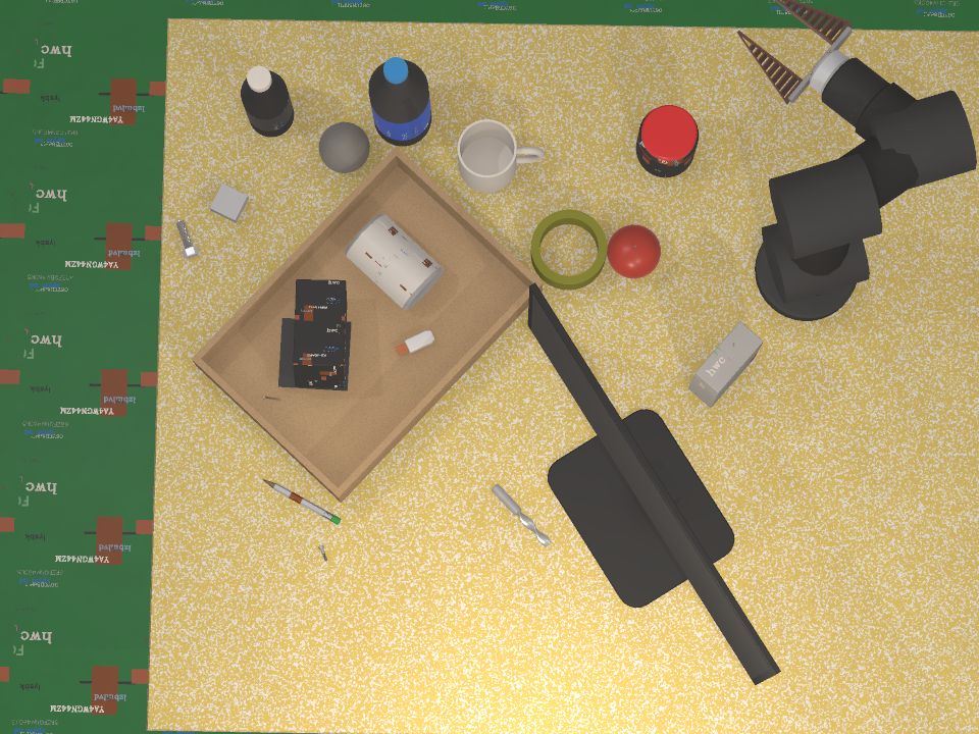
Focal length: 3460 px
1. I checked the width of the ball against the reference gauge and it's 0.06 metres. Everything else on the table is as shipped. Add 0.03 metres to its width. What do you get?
That comes to 0.09 metres.
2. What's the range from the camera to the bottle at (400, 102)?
The z-distance from the camera to the bottle at (400, 102) is 4.01 metres.
